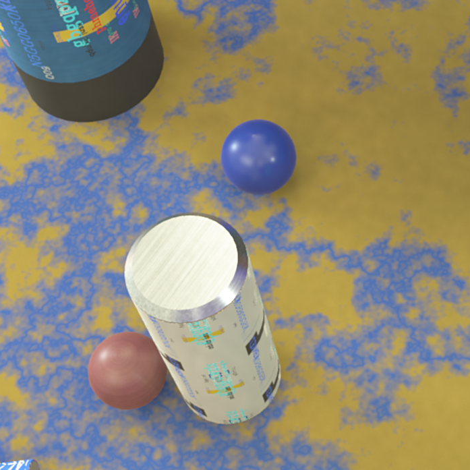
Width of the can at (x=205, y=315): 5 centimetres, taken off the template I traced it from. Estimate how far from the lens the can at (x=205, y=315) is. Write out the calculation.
Physical size: about 5.0 cm (your figure)
Edge pixels: (155, 344), (259, 292)
Size in pixels = sqrt((259 - 155)^2 + (344 - 292)^2) = 116 px
Focal length: about 1100 px
Depth = focal length * physical size / size in pixels = 1100 * 5.0 / 116 = 47.4 cm
